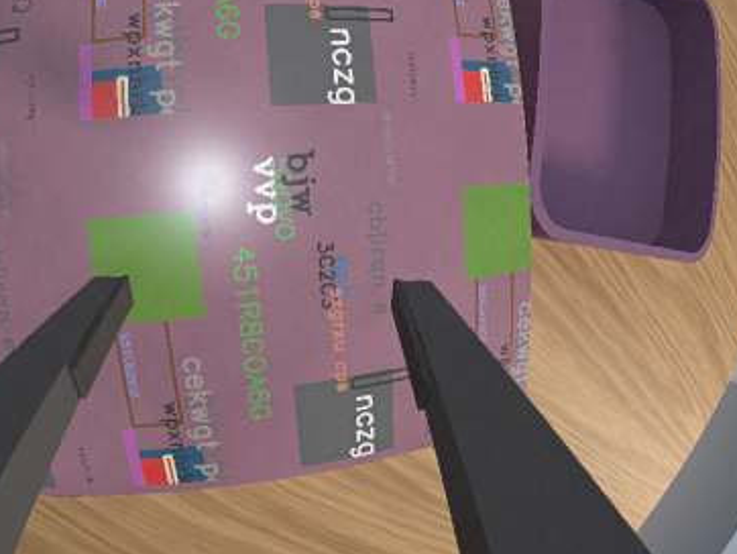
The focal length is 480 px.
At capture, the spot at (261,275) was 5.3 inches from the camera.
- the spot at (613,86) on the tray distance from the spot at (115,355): 11.1 inches
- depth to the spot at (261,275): 5.3 inches
